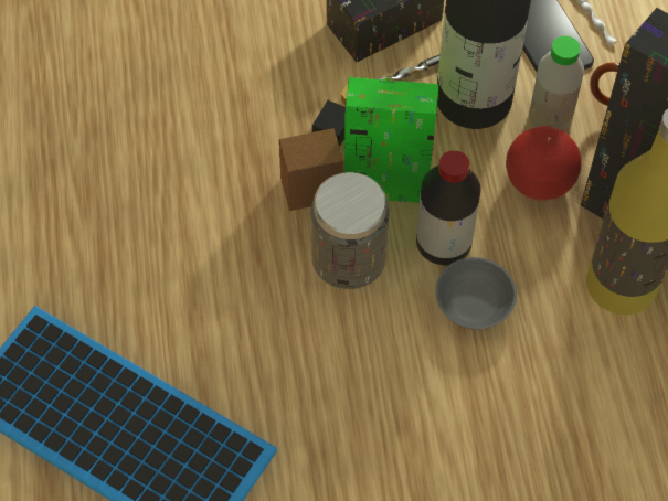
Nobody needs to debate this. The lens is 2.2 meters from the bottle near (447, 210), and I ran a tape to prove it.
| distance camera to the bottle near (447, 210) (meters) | 2.2 |
